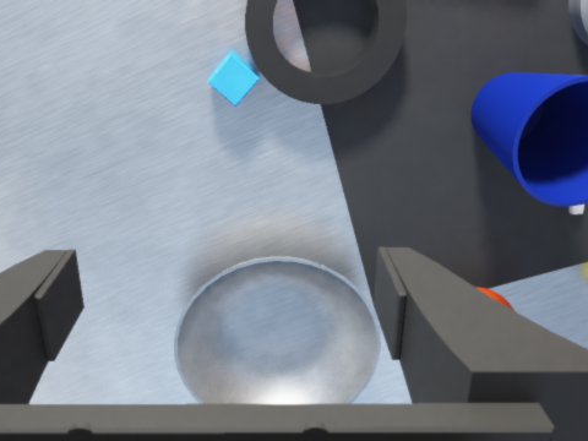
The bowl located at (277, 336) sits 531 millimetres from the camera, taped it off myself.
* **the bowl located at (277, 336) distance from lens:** 531 millimetres
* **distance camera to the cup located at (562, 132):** 441 millimetres
